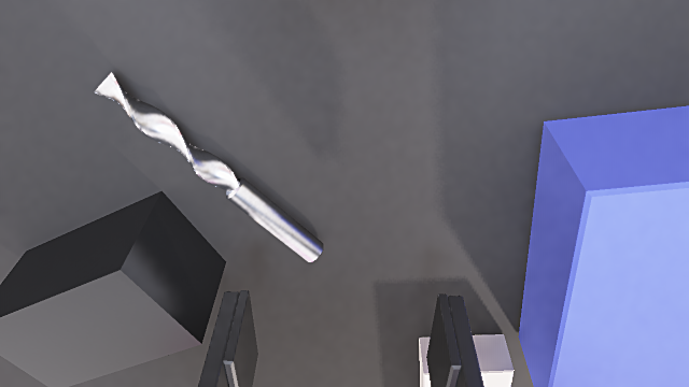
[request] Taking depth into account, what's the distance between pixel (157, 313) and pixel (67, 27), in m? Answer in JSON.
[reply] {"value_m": 0.064}
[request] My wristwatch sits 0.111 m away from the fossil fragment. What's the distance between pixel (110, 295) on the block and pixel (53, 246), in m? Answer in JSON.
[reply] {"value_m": 0.037}
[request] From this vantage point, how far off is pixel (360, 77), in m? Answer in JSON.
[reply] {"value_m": 0.106}
